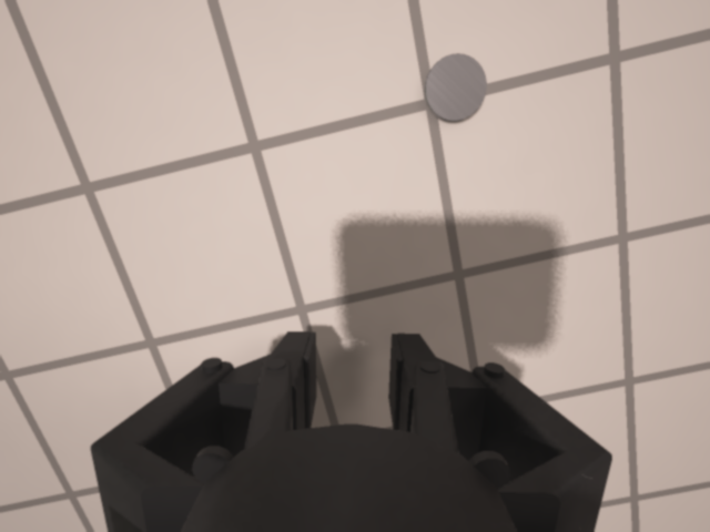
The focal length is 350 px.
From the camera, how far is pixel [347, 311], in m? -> 0.123 m
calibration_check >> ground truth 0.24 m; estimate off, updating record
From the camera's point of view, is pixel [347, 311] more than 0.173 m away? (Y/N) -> Y
